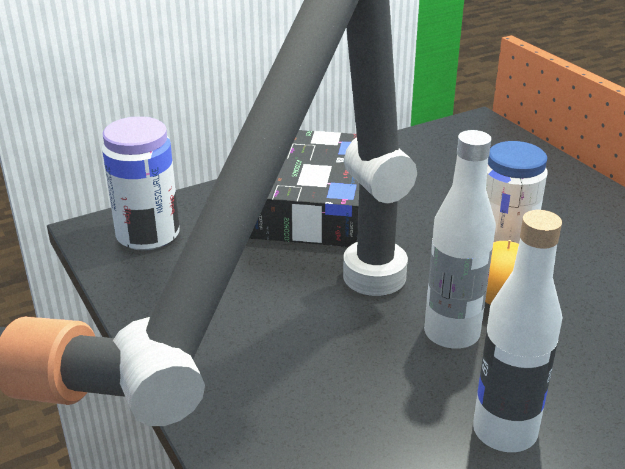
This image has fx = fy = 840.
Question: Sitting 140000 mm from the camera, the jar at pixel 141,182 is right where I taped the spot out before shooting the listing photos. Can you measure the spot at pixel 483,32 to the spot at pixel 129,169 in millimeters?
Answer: About 3374 mm, straight-line.

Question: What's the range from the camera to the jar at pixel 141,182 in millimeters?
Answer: Roughly 975 mm. The 140000 mm figure must have the wrong number or unit.

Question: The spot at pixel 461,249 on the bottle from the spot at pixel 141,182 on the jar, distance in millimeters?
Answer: Estimated: 385 mm.

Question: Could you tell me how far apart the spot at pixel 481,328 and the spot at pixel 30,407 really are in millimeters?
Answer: Close to 1411 mm.

